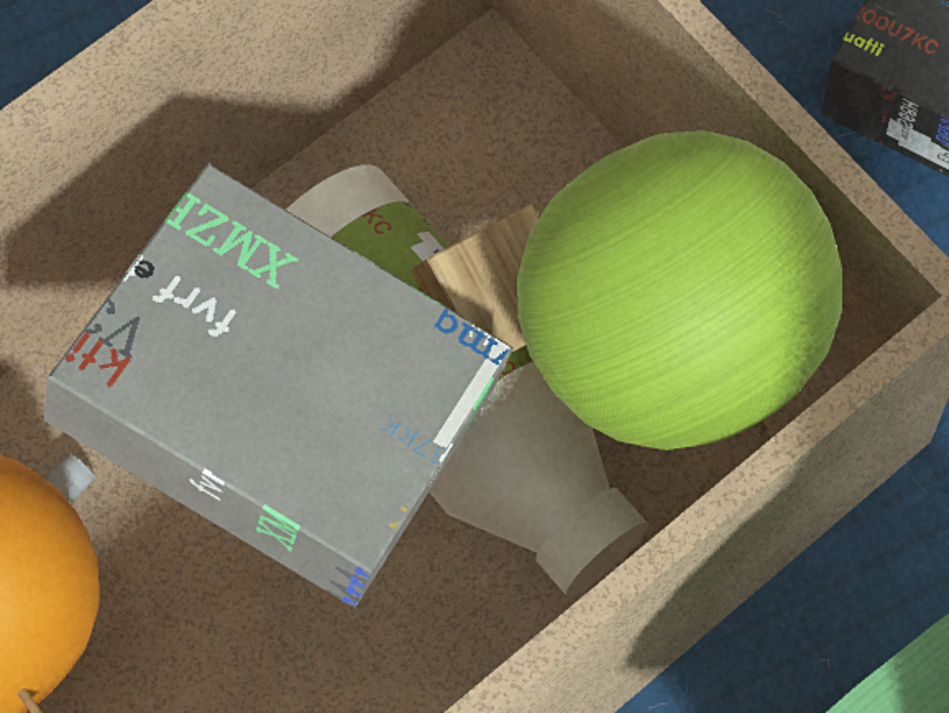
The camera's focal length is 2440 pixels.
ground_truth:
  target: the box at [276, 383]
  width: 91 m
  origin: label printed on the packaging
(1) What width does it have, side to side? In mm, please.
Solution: 91 m can't be right. It looks like about 91 mm.
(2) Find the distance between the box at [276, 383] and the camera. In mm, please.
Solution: The camera is 597 mm from the box at [276, 383].
